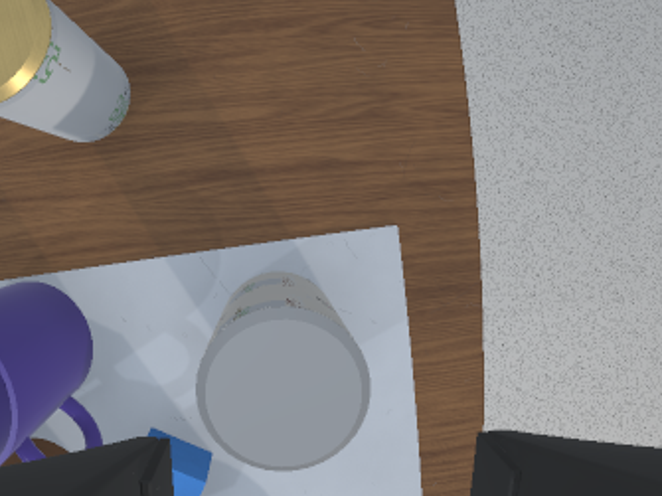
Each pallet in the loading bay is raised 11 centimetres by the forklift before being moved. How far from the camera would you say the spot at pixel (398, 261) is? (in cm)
32.7 centimeters

